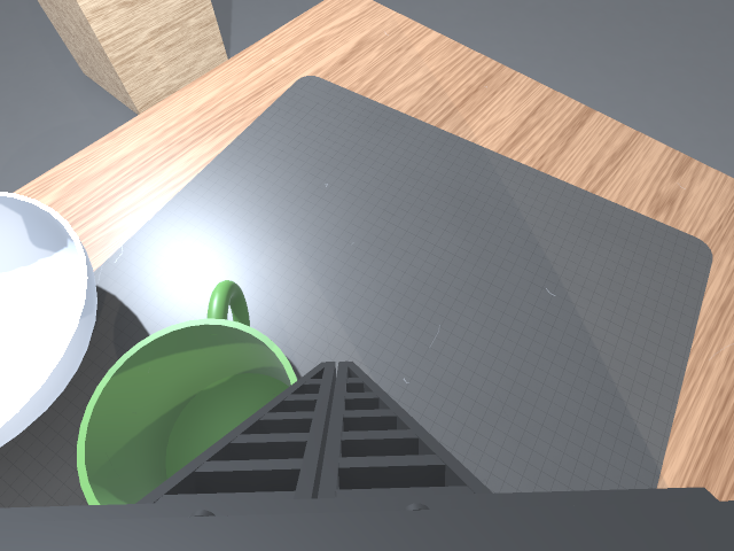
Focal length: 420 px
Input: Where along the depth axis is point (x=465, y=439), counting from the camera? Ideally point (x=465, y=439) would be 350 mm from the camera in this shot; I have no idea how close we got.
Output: Depth: 258 mm.
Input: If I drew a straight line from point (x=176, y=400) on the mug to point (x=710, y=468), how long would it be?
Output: The distance is about 318 mm.
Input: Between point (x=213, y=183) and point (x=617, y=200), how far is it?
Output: Estimated: 333 mm.
